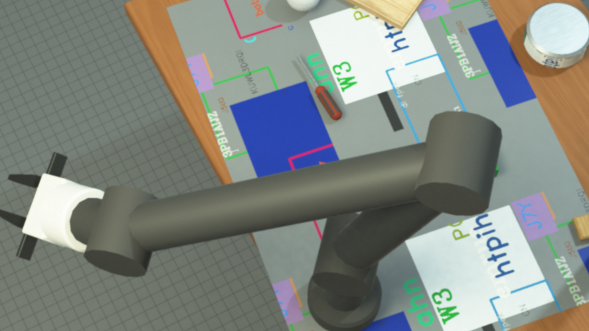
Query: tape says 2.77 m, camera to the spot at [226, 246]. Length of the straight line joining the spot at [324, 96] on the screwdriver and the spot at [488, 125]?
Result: about 0.61 m
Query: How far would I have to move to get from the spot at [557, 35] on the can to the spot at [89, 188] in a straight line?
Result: about 0.75 m
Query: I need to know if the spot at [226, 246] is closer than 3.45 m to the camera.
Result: yep
